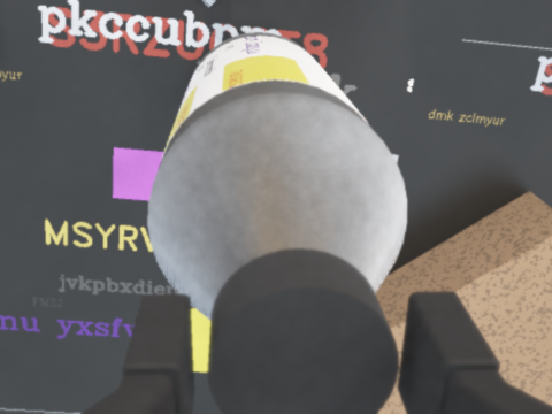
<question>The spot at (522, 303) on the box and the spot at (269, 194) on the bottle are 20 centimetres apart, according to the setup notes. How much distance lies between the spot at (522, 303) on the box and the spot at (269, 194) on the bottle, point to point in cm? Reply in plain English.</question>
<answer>Straight-line distance, the spot at (522, 303) on the box to the spot at (269, 194) on the bottle: 20 centimeters.</answer>
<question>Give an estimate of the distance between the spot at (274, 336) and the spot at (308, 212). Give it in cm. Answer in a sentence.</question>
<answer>The Euclidean distance from the spot at (274, 336) to the spot at (308, 212) measures 3 centimeters.</answer>
